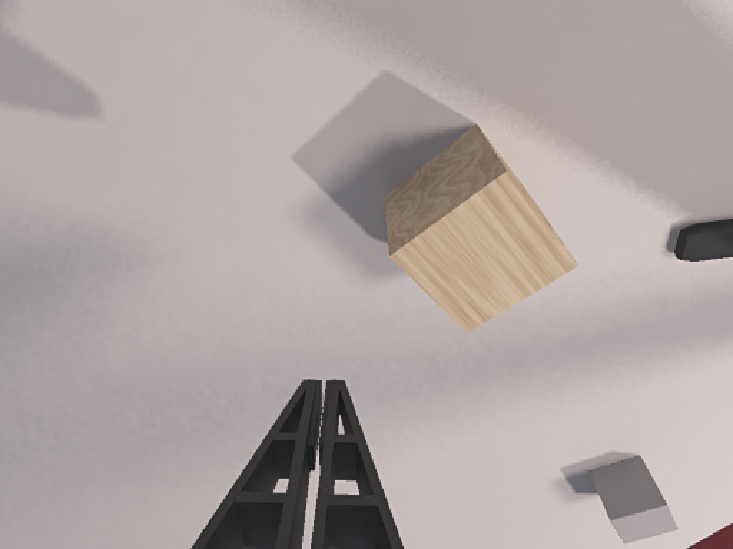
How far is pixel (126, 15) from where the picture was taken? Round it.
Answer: Approx. 16 cm.
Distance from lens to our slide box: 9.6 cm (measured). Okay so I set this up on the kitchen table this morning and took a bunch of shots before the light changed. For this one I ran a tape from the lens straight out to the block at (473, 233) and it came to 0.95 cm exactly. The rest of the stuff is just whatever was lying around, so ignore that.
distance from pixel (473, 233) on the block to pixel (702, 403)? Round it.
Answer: Approx. 22 cm.
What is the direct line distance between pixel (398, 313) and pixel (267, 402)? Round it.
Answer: Approx. 10 cm.
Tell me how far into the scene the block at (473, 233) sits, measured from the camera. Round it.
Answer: It looks closer to 16 cm, so I'd double-check that 0.95 cm.
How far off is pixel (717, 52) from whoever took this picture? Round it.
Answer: Approx. 17 cm.
